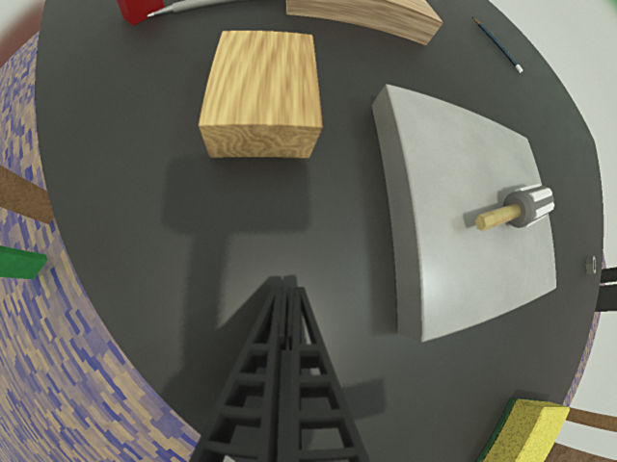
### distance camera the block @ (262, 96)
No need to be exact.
9 cm

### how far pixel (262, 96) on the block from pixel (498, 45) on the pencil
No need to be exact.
46 cm

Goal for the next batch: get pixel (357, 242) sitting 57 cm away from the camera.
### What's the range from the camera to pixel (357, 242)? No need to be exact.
12 cm

